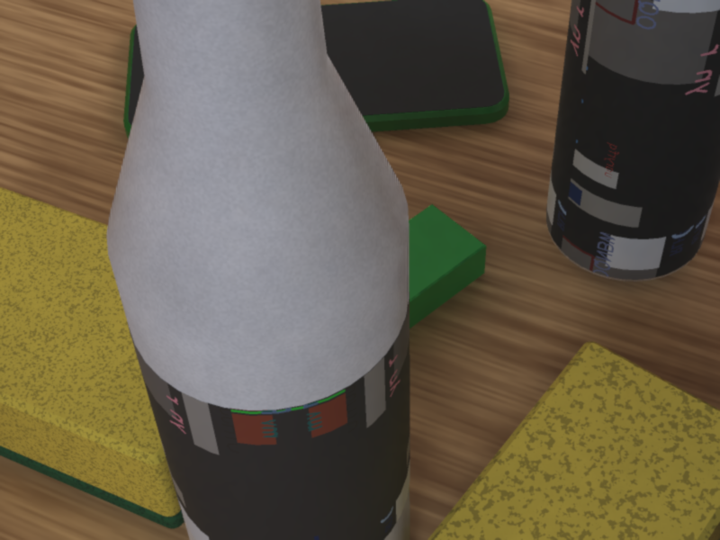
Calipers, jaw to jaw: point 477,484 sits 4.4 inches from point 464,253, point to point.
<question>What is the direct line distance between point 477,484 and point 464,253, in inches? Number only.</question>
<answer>4.4</answer>
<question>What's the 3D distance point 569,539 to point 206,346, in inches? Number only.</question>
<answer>5.8</answer>
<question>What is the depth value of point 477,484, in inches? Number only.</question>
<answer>14.7</answer>
